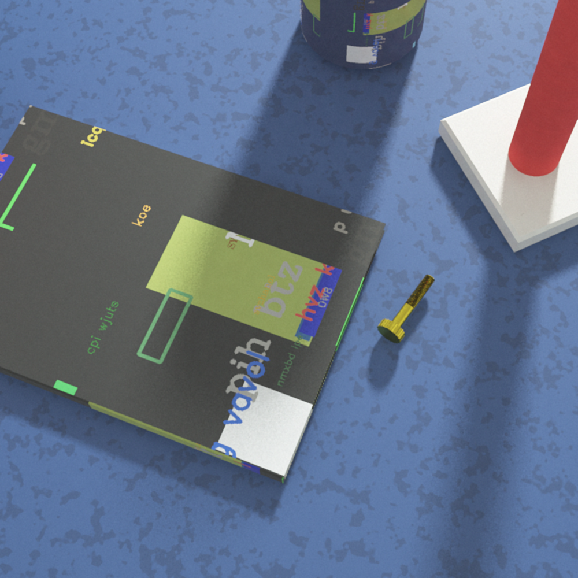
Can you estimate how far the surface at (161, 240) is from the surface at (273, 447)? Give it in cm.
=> 13 centimetres
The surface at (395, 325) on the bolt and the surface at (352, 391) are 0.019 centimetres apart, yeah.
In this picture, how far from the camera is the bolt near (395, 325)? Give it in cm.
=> 48.4 centimetres
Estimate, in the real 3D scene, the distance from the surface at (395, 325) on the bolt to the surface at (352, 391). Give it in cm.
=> That 0.019 centimetres doesn't fit this picture. I'd estimate 4 centimetres.
